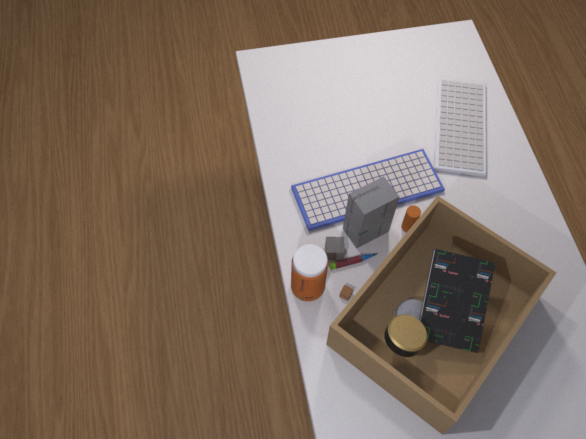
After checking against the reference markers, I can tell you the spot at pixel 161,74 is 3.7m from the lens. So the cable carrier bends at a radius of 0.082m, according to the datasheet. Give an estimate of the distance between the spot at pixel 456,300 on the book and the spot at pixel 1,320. 2.12m
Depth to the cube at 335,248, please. 2.05m
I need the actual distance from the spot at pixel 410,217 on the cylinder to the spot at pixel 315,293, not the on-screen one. 0.4m
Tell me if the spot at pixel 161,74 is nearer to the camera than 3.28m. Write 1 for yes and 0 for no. 0
